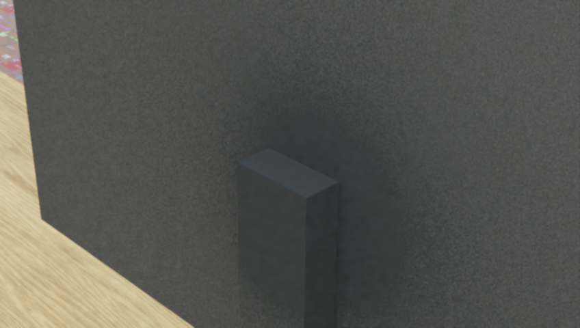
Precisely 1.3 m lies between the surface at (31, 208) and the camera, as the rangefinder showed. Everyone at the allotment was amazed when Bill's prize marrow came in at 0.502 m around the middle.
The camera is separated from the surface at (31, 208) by 1.3 m.
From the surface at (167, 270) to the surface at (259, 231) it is 0.205 m.
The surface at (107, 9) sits 0.802 m from the camera.
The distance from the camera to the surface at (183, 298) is 0.868 m.
